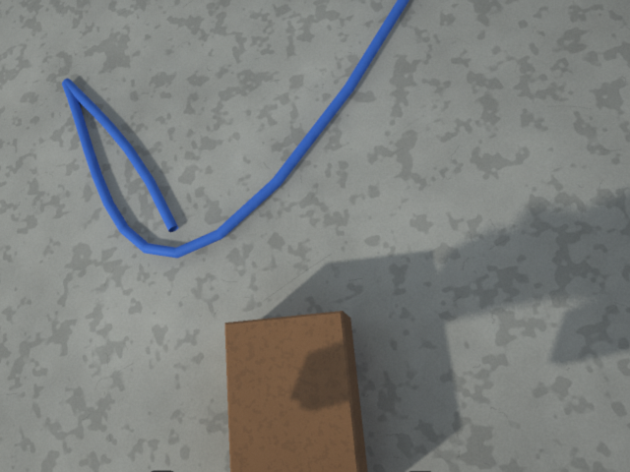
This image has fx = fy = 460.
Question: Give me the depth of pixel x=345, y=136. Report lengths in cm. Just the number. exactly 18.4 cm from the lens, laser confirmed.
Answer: 18.4

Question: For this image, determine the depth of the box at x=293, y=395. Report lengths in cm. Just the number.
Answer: 13.4

